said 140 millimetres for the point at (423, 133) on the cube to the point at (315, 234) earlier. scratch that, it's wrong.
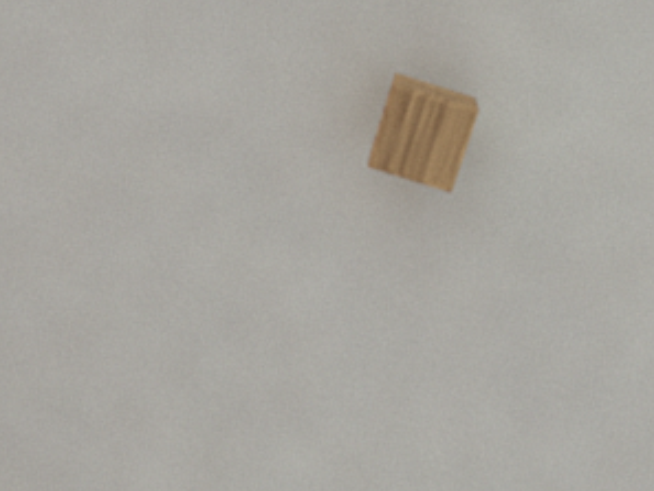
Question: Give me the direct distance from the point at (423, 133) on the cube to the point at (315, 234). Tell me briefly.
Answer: The point at (423, 133) on the cube and the point at (315, 234) are 63 millimetres apart.

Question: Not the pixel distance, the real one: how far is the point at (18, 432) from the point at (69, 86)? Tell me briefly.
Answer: Going straight from the point at (18, 432) to the point at (69, 86) covers 133 millimetres.

